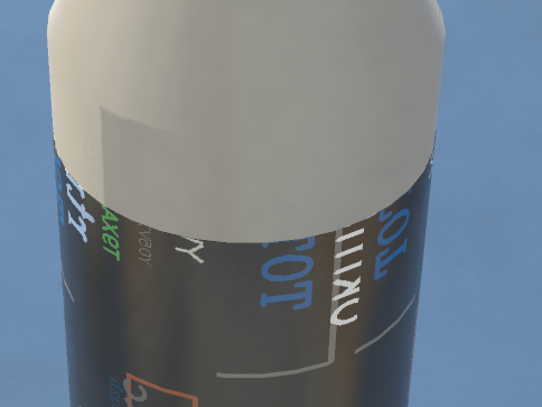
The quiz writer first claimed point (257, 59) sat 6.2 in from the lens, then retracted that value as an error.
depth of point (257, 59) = 9.2 in
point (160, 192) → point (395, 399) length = 2.5 in
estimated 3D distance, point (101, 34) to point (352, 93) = 1.4 in
